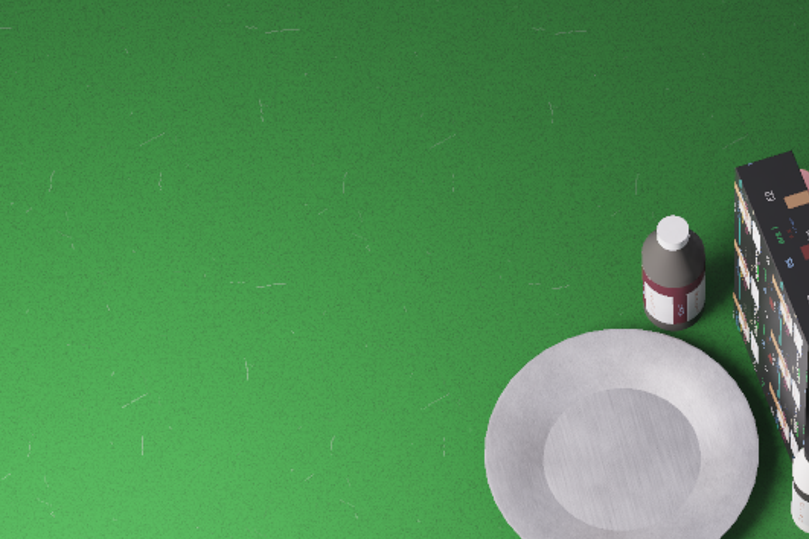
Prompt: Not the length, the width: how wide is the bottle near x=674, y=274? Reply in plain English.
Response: 6 cm or so.

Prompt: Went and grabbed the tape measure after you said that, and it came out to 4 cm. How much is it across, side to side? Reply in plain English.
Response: 4 cm wide.

